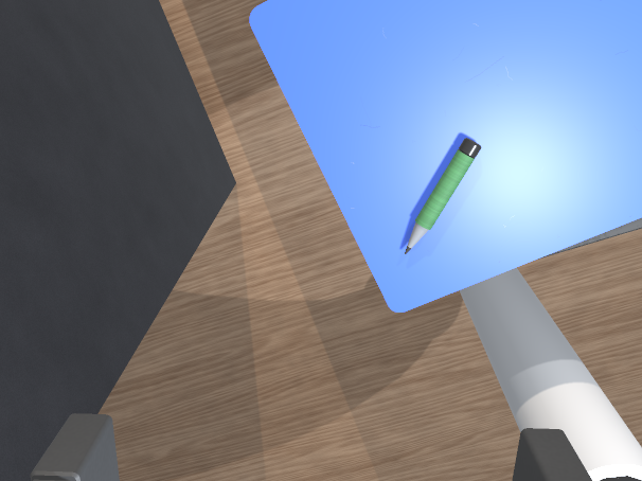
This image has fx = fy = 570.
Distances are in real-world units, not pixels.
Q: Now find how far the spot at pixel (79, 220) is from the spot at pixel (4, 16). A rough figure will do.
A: The distance is about 19 cm.
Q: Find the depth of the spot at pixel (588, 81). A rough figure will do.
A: 36 cm, roughly.
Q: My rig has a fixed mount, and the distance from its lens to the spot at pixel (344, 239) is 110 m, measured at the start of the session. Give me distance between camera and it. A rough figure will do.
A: That 110 m doesn't fit this picture. I'd estimate 109 cm.
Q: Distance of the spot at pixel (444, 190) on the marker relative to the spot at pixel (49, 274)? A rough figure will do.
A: I'd say 31 cm.
